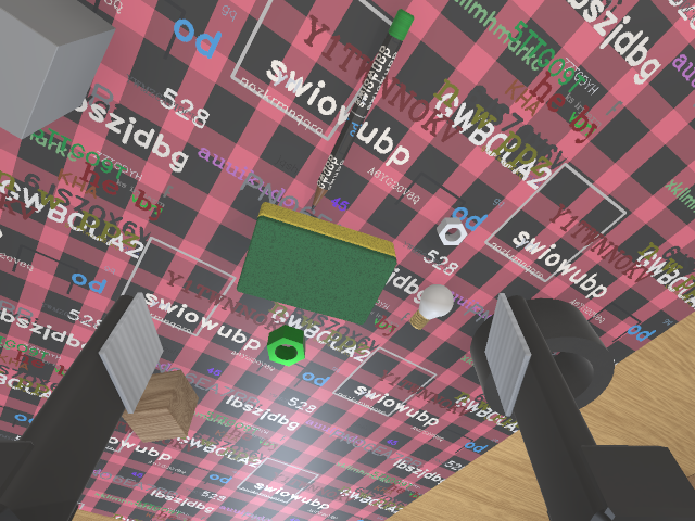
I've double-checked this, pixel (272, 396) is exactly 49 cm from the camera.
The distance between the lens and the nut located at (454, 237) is 36.7 cm.
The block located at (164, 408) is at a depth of 42.2 cm.
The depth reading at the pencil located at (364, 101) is 29.7 cm.
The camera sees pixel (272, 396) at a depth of 49 cm.
